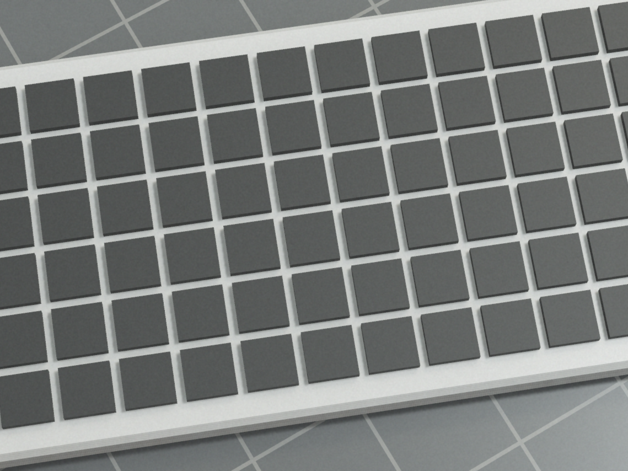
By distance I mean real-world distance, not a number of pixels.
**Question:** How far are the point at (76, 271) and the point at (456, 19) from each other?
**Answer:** about 15 centimeters

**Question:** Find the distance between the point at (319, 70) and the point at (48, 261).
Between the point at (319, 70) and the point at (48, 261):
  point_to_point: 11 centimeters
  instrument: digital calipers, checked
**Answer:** 11 centimeters

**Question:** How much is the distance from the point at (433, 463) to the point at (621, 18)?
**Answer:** about 16.3 centimeters

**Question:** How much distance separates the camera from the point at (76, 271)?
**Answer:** about 58.8 centimeters

